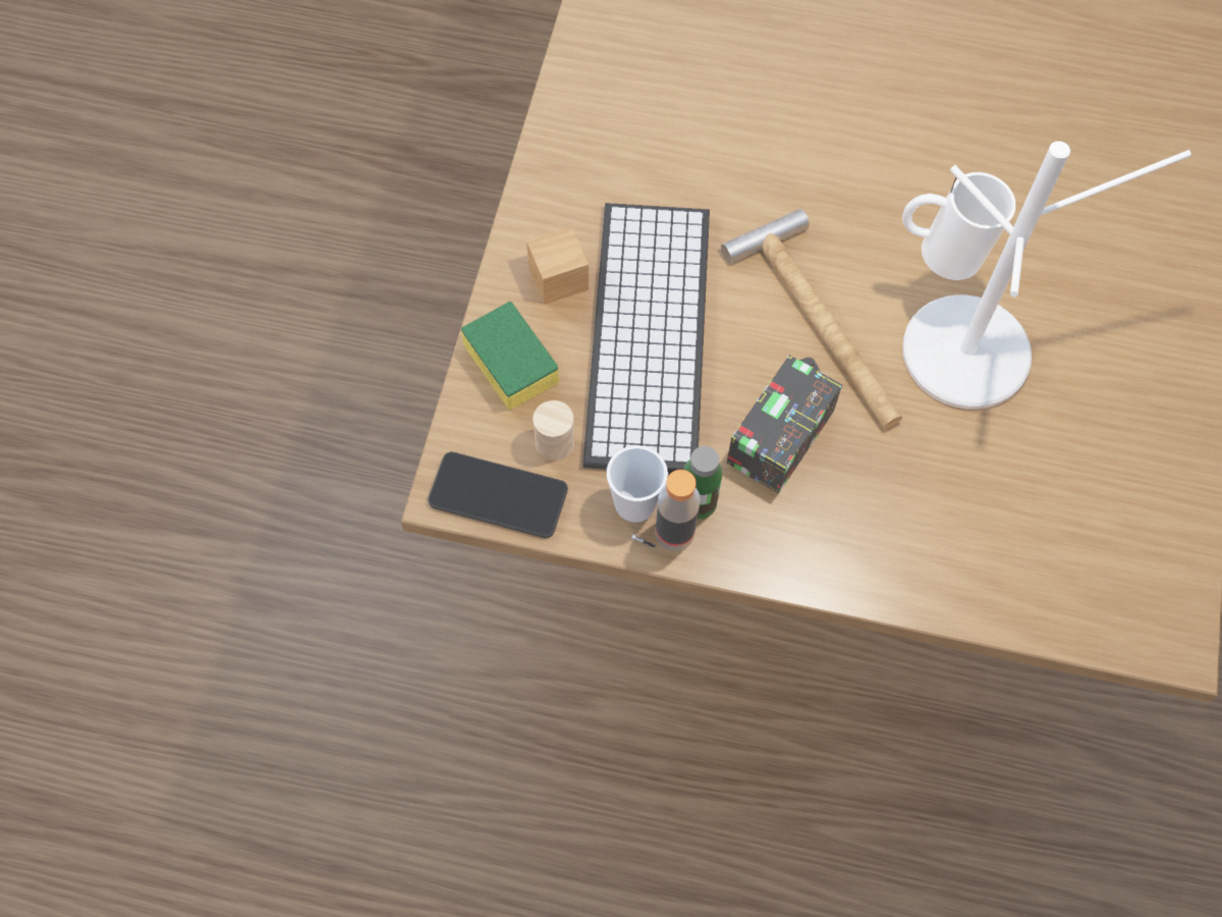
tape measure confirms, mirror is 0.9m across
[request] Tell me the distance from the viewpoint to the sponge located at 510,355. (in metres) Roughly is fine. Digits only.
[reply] 1.7
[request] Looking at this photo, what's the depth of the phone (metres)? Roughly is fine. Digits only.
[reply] 1.6
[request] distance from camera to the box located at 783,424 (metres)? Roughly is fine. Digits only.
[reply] 1.6
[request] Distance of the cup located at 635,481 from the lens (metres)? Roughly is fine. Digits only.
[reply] 1.6
